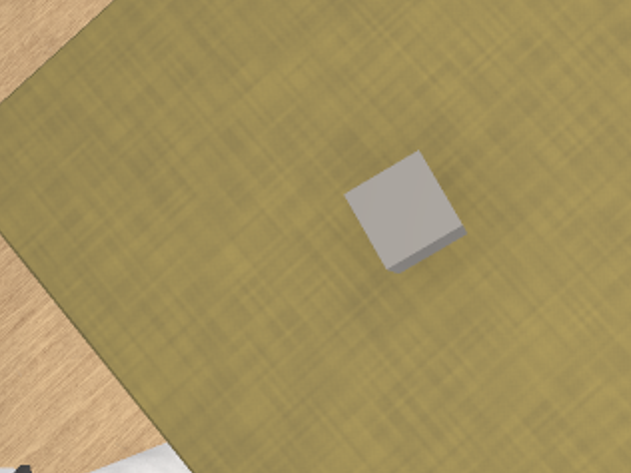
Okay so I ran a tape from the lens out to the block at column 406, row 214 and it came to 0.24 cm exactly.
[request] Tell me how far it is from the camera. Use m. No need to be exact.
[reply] About 0.24 metres, going by the photo. Is 0.24 cm a typo?
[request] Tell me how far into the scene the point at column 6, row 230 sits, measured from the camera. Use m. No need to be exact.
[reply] 0.31 metres.
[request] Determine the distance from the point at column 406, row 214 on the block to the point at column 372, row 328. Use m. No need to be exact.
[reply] 0.05 metres.
